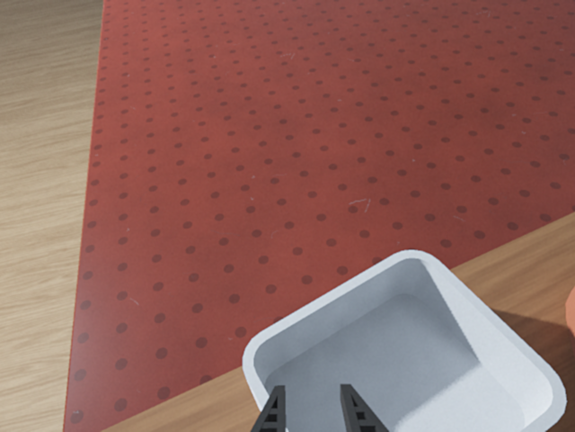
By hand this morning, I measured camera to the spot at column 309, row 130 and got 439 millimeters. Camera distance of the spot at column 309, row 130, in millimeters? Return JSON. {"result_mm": 439}
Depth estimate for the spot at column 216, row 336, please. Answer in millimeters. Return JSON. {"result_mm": 301}
